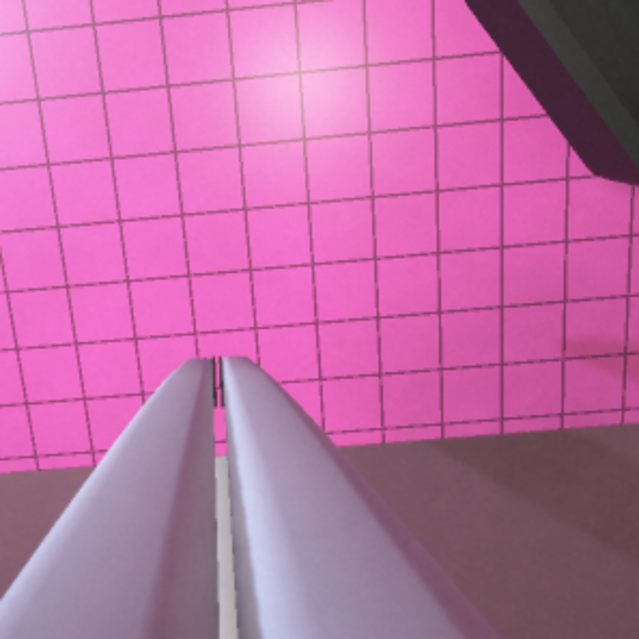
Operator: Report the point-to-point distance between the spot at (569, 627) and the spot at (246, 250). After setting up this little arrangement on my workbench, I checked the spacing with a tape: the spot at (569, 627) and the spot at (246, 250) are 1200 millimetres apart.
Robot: 1200 millimetres
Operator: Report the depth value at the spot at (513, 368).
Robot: About 260 millimetres
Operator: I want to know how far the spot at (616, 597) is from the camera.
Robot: About 1211 millimetres
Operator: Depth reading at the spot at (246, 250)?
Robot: About 228 millimetres
